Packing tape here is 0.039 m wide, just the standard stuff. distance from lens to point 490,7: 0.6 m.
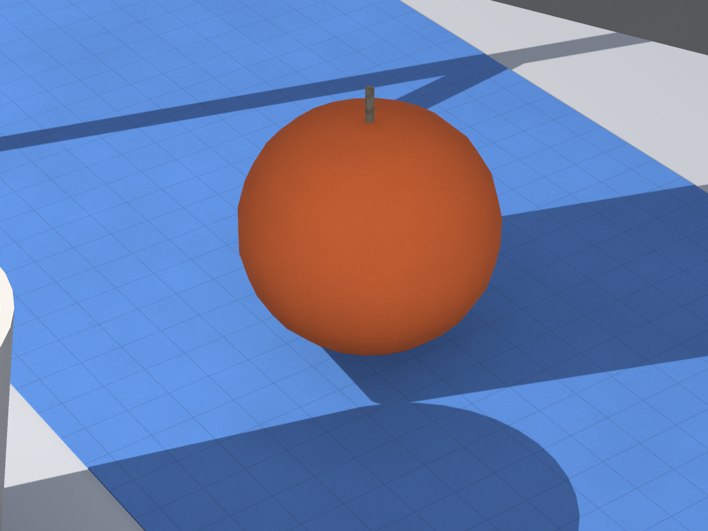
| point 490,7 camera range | 0.6 m |
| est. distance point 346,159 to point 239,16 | 0.183 m |
